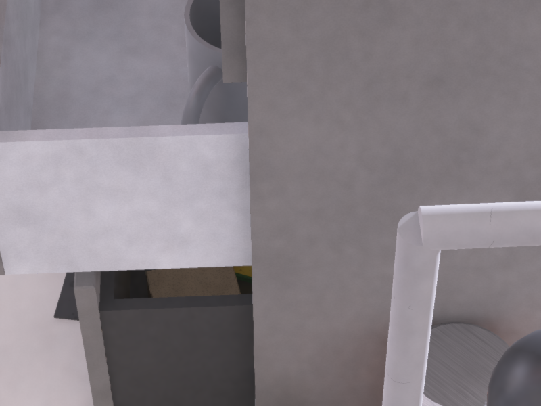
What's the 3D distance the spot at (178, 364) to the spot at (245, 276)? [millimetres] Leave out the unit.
115
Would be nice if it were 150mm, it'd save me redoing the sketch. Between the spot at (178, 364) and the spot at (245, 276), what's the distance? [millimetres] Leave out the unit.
115
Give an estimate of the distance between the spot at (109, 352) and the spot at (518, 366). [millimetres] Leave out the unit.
328
